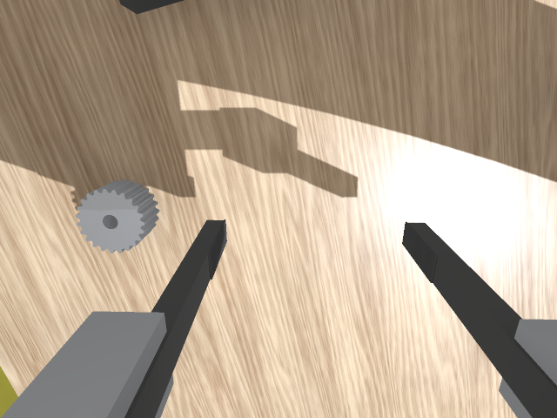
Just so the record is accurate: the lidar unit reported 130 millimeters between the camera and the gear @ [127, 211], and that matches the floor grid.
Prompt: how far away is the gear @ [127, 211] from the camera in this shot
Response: 130 millimeters

